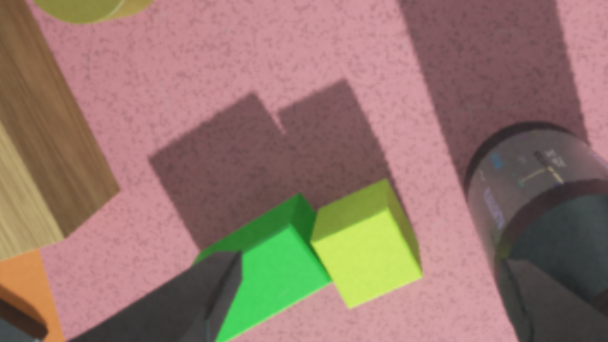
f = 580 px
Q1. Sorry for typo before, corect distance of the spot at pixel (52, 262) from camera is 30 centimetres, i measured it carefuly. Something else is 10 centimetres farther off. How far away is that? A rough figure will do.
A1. 40 centimetres.

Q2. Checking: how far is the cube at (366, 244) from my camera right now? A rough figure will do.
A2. 24 centimetres.

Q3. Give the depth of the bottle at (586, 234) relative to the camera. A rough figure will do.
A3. 16 centimetres.

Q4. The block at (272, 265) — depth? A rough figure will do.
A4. 25 centimetres.

